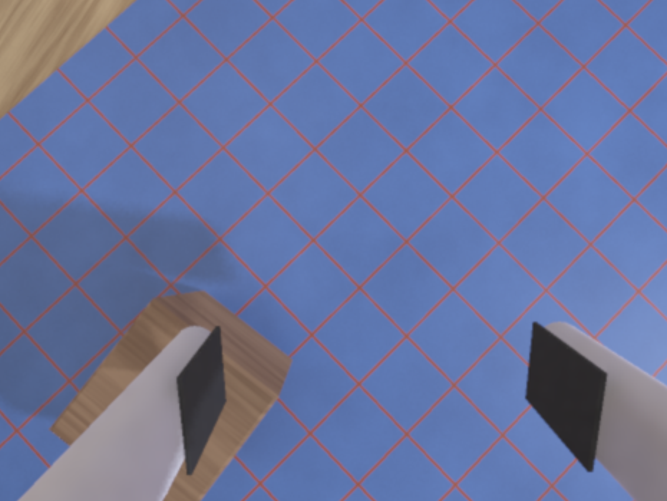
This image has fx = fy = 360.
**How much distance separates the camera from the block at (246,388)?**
Roughly 105 millimeters.

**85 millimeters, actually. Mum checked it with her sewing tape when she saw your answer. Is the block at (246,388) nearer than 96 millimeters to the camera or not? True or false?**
True.

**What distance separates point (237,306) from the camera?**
Roughly 124 millimeters.

